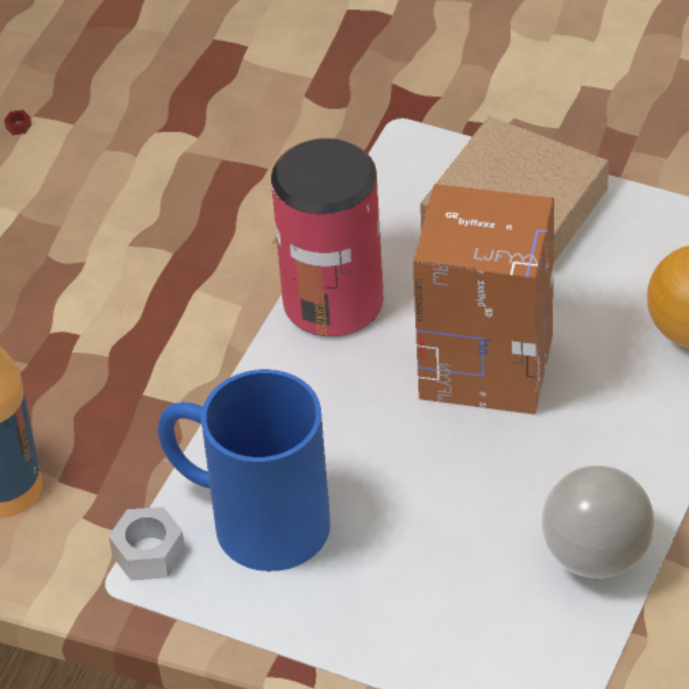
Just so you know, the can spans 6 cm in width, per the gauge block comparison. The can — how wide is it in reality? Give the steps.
Real size = 6.0 cm, as given
There's nothing to calculate: the width is 6.0 cm.
